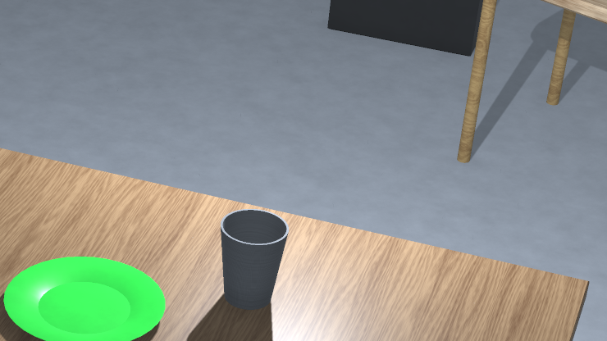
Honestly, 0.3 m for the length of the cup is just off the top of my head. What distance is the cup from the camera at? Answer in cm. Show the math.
Actual size ~ 13.6 cm
Endpoints: (254, 209), (254, 309)
Size in pixels = 309 - 209 = 100 px
Focal length ~ 1920 px
Distance = focal length * actual size / size in pixels = 1920 * 13.6 / 100 = 261.1 cm
